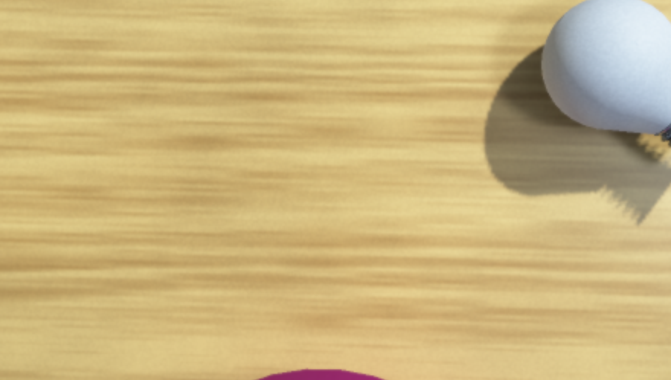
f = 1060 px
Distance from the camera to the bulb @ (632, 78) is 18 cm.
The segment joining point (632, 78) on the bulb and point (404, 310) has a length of 6.1 cm.
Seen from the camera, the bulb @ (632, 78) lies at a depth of 18 cm.
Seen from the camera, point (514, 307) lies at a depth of 20.6 cm.
